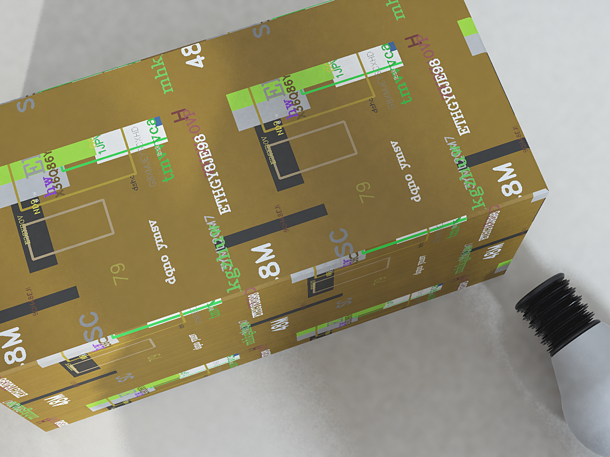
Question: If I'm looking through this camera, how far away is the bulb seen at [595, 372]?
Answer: 28.9cm

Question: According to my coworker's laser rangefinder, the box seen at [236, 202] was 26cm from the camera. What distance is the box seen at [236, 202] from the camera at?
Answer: 26cm

